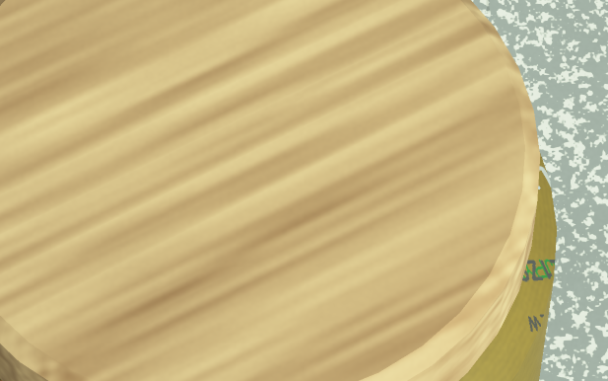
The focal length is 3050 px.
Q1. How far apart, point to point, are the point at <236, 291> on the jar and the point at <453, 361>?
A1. Around 28 millimetres, point to point.

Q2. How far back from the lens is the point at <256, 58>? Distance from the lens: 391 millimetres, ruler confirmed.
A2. The camera is 391 millimetres from the point at <256, 58>.

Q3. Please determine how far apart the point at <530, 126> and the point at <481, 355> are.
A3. It comes to 30 millimetres.

